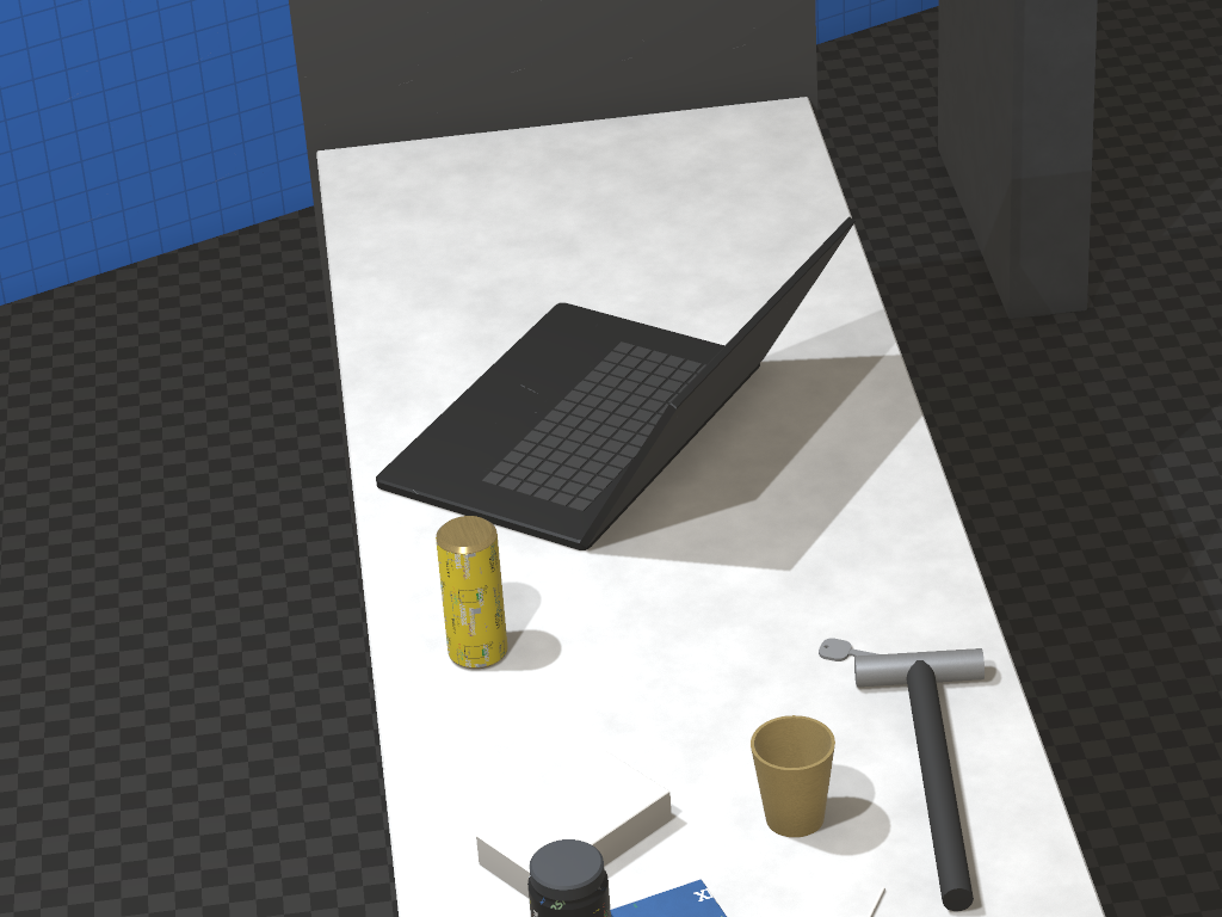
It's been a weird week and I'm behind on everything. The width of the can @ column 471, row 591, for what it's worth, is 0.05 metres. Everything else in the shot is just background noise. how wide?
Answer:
0.05 metres
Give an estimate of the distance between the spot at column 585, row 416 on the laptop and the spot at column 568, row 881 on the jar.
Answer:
0.78 metres
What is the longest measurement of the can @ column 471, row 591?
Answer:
0.13 metres
